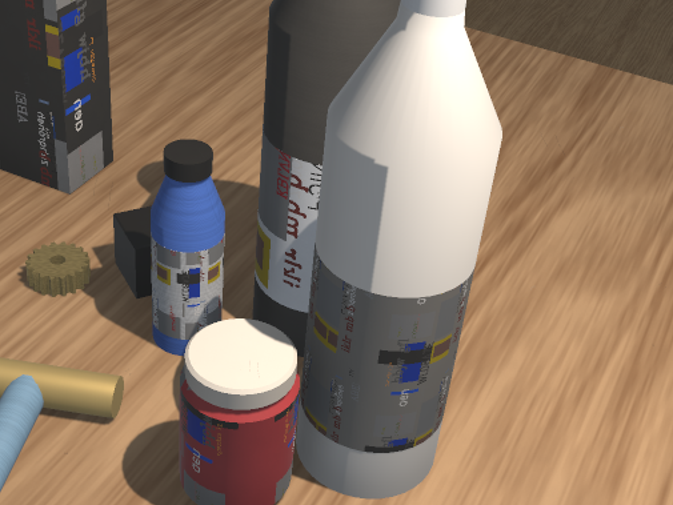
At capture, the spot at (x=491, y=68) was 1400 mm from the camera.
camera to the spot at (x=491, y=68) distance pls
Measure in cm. 140 centimeters from the camera.
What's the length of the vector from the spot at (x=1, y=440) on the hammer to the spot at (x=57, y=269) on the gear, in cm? Straight line: 21.6 centimeters.
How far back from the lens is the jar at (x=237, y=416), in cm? The camera is 70.3 centimeters from the jar at (x=237, y=416).
